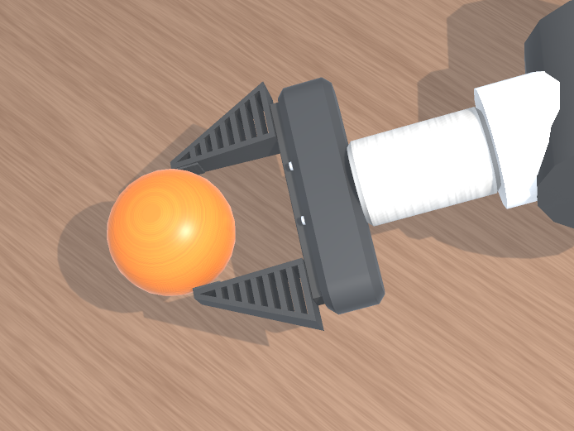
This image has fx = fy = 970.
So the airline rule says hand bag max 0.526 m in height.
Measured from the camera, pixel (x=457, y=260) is 0.675 m away.
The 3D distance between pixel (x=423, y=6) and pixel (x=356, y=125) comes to 0.136 m.
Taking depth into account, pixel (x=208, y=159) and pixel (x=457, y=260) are 0.205 m apart.
